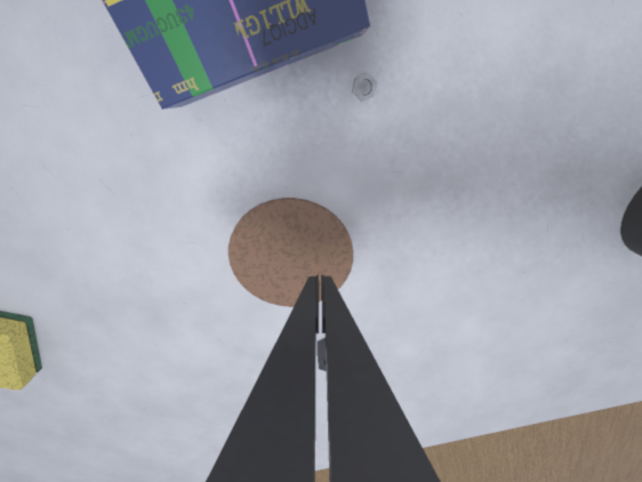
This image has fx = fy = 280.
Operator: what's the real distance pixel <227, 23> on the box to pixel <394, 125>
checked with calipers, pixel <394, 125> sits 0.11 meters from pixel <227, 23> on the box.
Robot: 0.11 meters.
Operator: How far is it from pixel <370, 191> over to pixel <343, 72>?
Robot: 0.078 meters.
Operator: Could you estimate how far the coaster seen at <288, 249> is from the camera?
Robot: 0.226 meters.
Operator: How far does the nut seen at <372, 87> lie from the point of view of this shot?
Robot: 0.172 meters.
